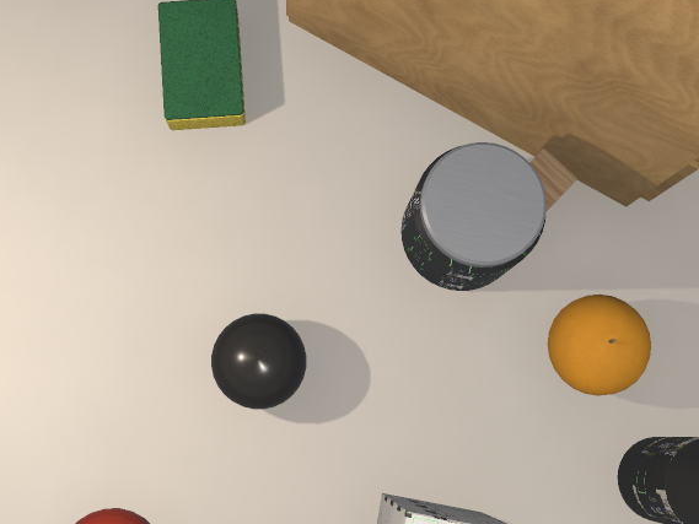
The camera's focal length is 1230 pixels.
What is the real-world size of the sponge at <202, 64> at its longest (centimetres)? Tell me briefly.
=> About 9.2 cm.
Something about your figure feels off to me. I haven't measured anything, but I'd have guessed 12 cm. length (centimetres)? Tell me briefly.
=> Around 9.2 cm, longest side.
